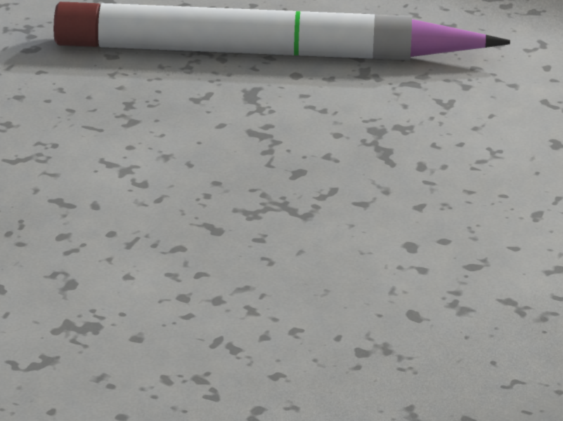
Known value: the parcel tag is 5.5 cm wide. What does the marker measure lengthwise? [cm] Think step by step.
Depth ≈ 72.1 cm
Edges: (53, 23), (510, 42)
Span in pixels = √((510 - 53)² + (42 - 23)²) = 457 px
Focal length ≈ 2330 px
Actual span = depth · span in pixels / focal length = 72.1 · 457 / 2330 = 14.1 cm
